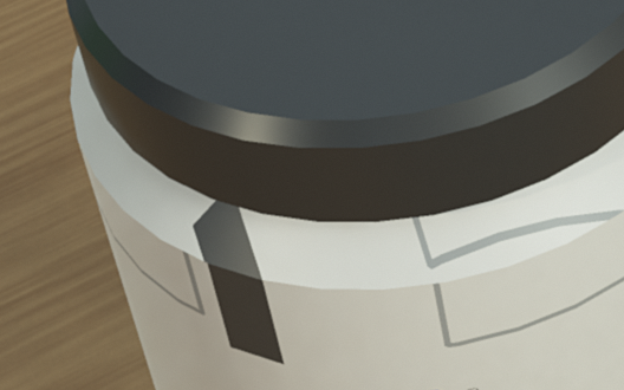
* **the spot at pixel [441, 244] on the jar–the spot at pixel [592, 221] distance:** 0.016 m.
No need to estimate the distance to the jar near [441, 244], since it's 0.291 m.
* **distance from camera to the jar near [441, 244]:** 0.291 m.
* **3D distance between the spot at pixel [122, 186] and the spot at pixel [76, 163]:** 0.179 m.
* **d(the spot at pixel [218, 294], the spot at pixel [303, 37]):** 0.031 m.
